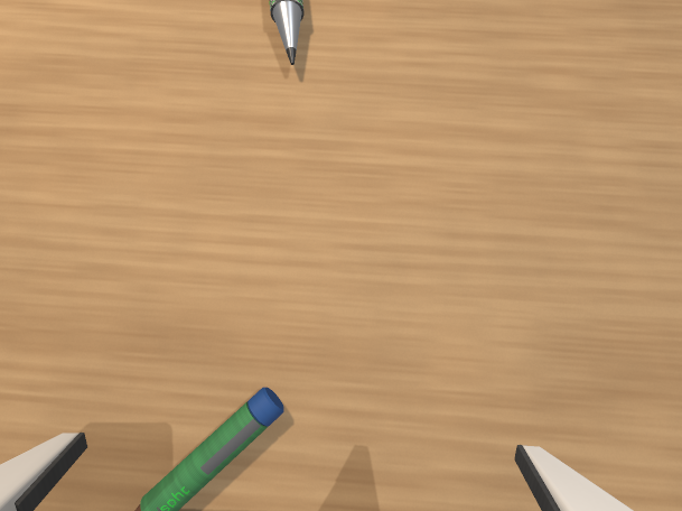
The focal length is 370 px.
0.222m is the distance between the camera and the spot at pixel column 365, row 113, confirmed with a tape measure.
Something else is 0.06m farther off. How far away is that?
0.282m
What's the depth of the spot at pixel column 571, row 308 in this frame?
approx. 0.197m
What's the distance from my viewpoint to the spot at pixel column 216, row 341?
approx. 0.196m
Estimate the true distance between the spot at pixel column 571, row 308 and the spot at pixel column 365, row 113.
approx. 0.159m
